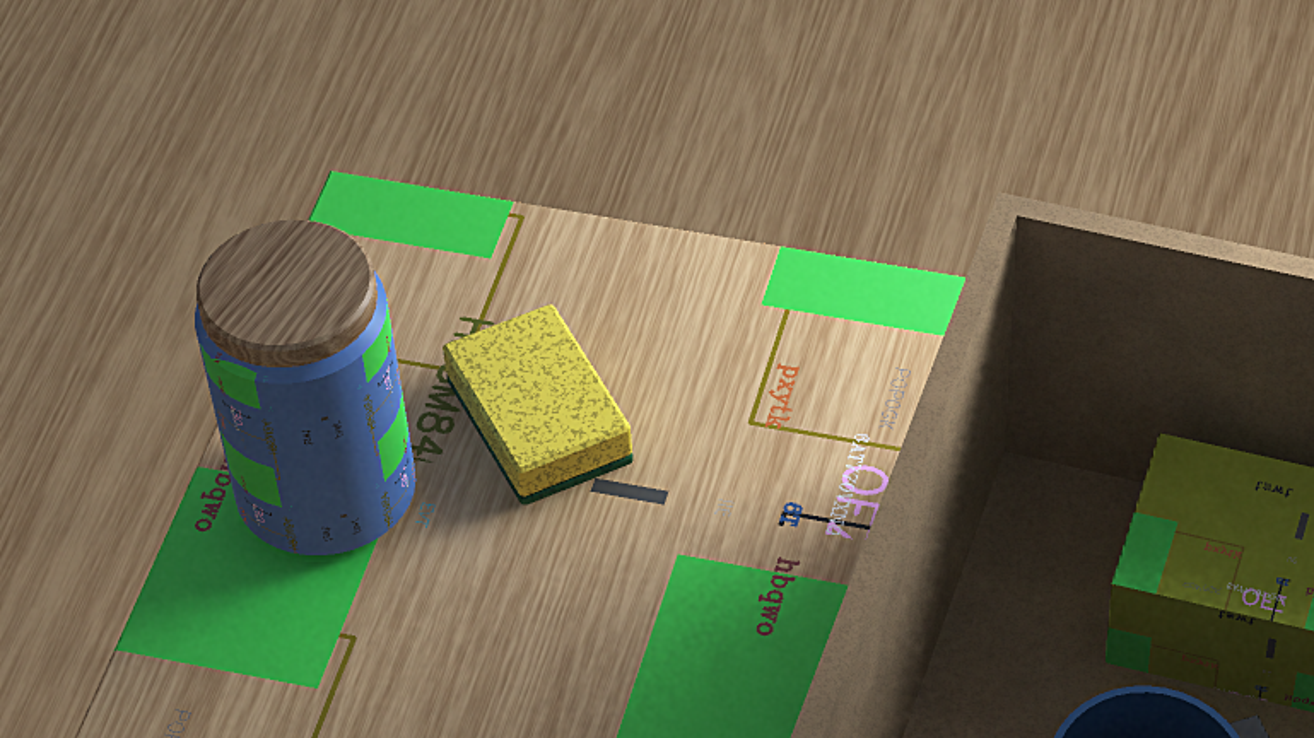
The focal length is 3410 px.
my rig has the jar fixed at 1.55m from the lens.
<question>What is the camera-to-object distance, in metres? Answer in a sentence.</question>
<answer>Measured from the camera, the jar is 1.55m away.</answer>
